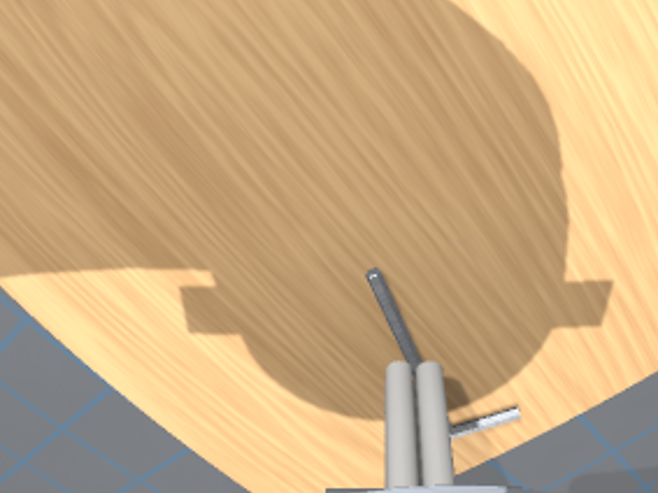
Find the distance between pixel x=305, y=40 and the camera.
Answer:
11 centimeters.
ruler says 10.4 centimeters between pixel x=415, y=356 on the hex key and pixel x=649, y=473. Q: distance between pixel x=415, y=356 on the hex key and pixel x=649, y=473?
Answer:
10.4 centimeters.
